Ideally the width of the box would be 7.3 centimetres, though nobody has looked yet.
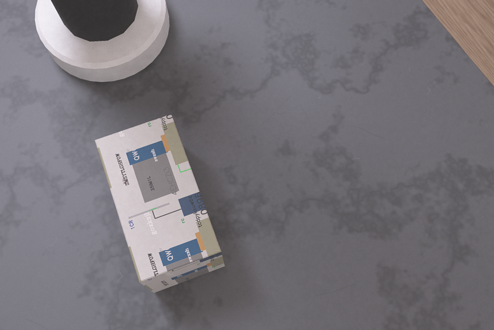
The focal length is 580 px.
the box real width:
6.5 centimetres
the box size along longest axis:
13.7 centimetres
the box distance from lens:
45.8 centimetres
